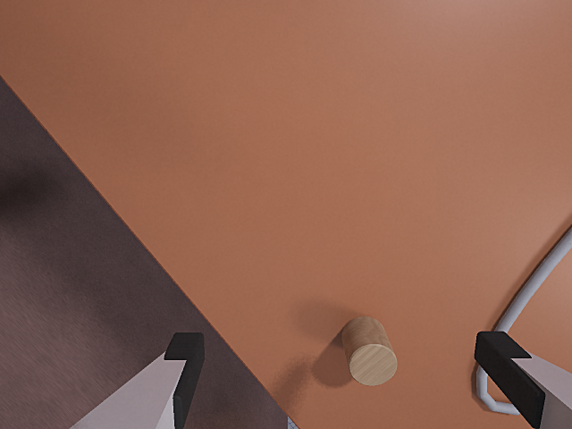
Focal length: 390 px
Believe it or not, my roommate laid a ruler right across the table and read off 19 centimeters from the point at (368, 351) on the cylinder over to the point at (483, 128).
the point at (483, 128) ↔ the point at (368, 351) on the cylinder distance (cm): 19
